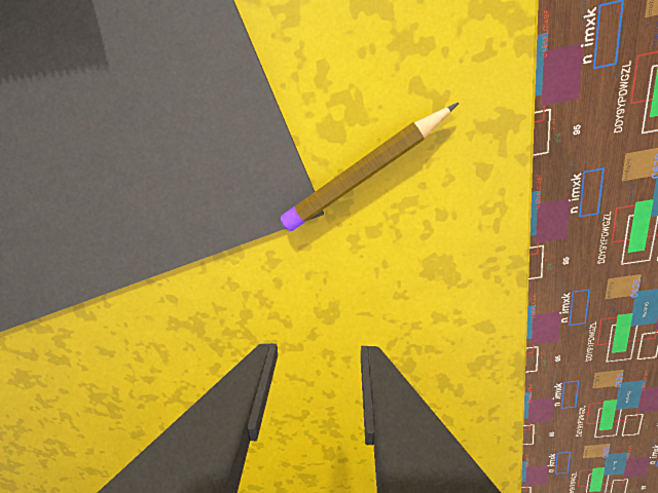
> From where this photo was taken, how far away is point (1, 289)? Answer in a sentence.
Point (1, 289) sits about 0.197 meters away.
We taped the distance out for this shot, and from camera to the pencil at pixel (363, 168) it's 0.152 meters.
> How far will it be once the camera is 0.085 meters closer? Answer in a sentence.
Going by the figure you gave, it's 0.067 meters.
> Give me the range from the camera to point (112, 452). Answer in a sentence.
It's 0.257 meters away.
